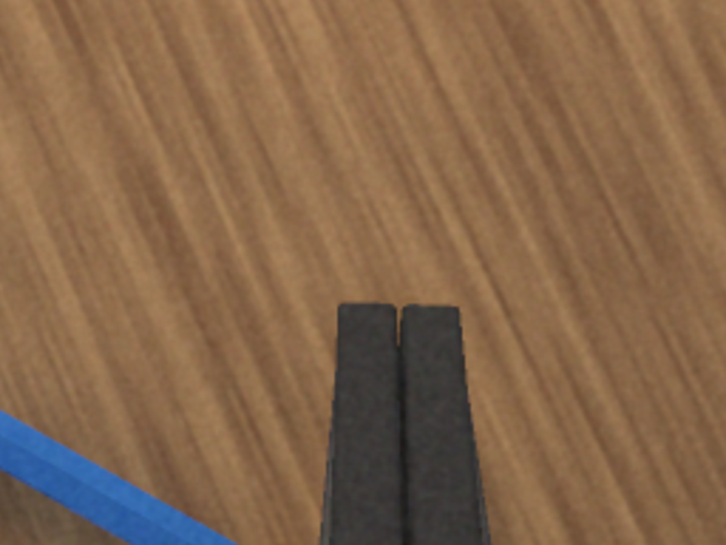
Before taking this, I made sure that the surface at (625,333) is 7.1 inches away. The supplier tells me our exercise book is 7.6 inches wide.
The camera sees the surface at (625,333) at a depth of 7.1 inches.
